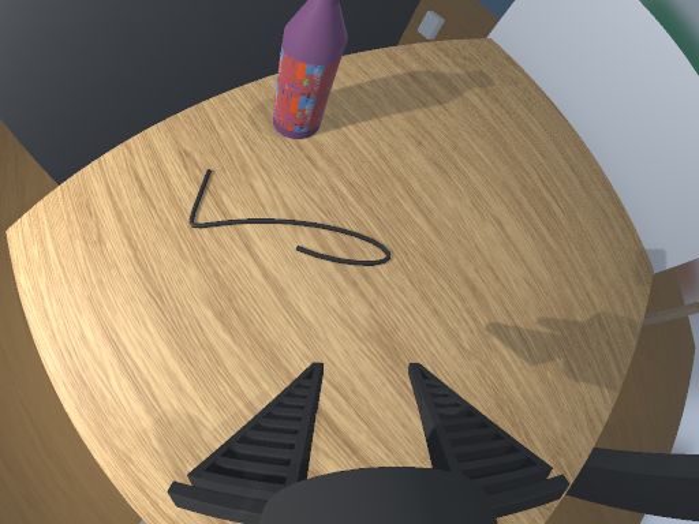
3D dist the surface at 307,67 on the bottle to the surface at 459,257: 12 inches
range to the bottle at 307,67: 10 inches
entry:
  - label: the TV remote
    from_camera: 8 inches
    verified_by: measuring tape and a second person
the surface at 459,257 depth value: 15 inches
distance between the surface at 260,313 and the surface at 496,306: 12 inches
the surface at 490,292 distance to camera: 15 inches
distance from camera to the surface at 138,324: 10 inches
